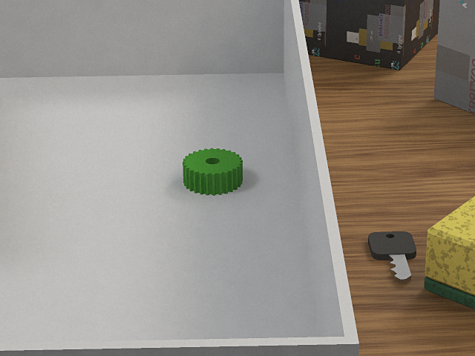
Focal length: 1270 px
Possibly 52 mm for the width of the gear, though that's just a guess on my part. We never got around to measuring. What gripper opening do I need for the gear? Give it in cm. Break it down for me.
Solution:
Distance from the camera ≈ 63.7 cm
Opposite edges: (183, 172), (242, 172)
Size in pixels = 242 − 183 = 59 px
Actual size = distance from the camera × size in pixels / focal length = 63.7 × 59 / 1270 = 3.0 cm
